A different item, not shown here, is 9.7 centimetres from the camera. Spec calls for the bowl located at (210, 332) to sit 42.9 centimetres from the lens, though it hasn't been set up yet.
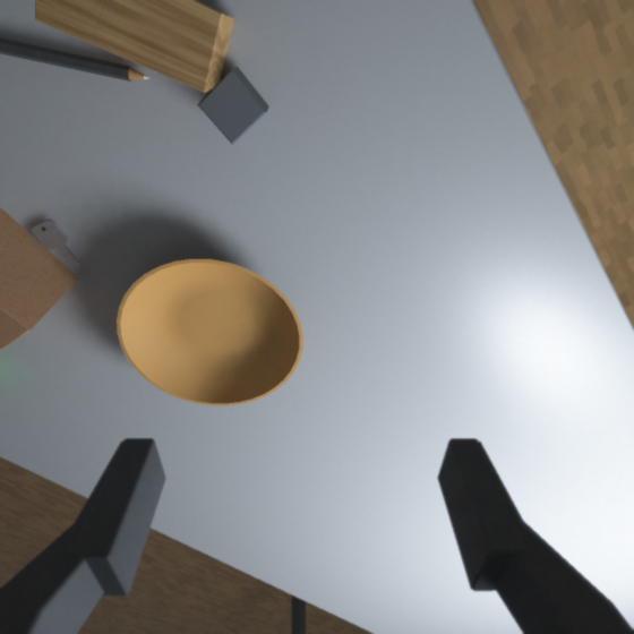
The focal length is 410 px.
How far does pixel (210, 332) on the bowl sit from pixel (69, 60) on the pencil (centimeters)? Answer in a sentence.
The 3D distance between pixel (69, 60) on the pencil and pixel (210, 332) on the bowl comes to 22 centimetres.
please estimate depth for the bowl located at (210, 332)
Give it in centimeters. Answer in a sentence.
Relative to the camera, the bowl located at (210, 332) sits at a depth of 37.6 centimetres.
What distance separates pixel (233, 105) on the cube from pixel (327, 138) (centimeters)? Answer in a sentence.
In the real scene, pixel (233, 105) on the cube and pixel (327, 138) are separated by 7.1 centimetres, point to point.
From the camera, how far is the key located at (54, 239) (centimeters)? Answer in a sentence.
Relative to the camera, the key located at (54, 239) sits at a depth of 32.1 centimetres.
